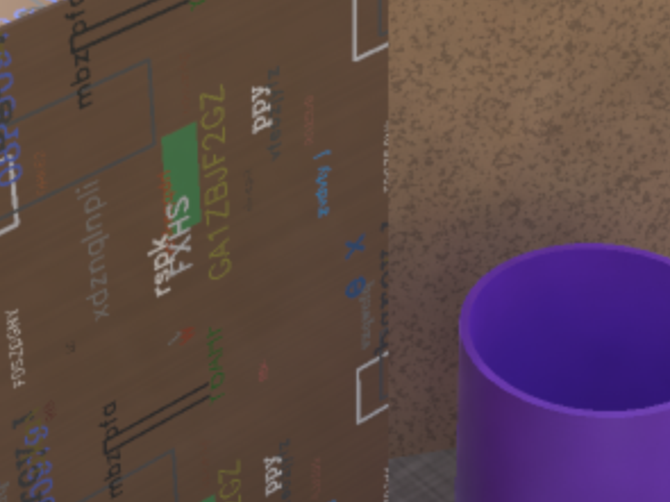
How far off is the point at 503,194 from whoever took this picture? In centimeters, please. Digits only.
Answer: 88
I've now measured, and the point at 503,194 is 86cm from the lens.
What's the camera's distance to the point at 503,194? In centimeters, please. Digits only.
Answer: 86
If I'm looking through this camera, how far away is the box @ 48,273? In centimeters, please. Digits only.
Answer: 64
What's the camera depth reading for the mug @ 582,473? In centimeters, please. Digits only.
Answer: 78
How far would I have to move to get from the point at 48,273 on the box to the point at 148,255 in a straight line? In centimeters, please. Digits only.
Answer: 3
